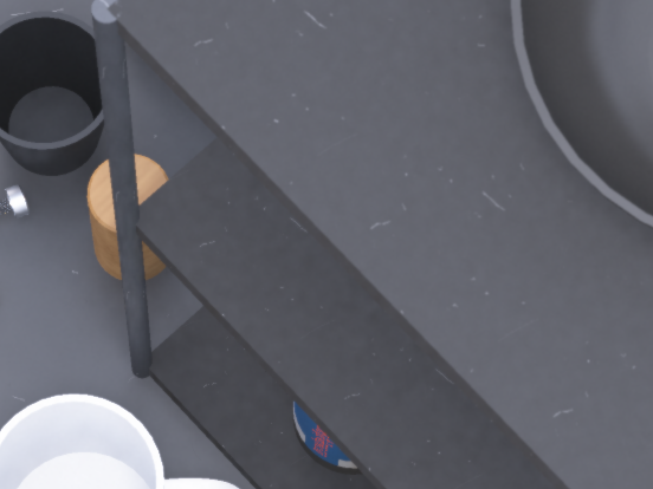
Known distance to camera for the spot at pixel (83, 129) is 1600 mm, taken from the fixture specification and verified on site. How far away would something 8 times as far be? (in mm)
12800 mm
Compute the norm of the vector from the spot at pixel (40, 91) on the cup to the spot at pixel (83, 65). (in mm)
41 mm
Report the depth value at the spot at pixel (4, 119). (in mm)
1589 mm
